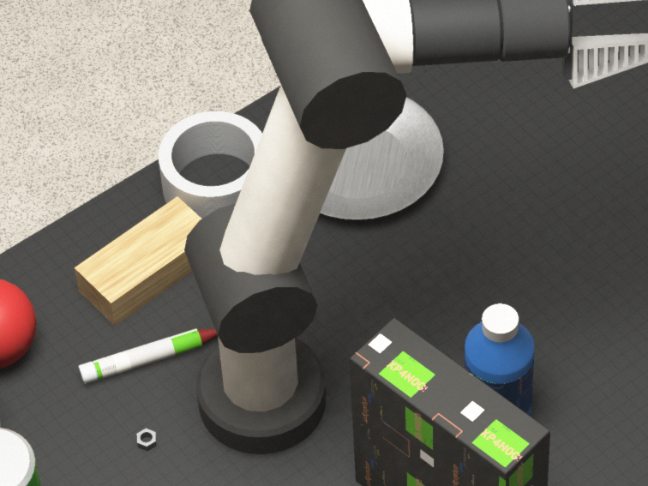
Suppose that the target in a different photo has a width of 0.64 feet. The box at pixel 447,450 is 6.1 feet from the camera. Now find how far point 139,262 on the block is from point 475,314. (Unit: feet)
0.8 feet
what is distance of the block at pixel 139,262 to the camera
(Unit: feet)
6.8 feet
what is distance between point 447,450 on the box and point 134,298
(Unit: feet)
1.1 feet
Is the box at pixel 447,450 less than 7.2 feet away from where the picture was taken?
yes
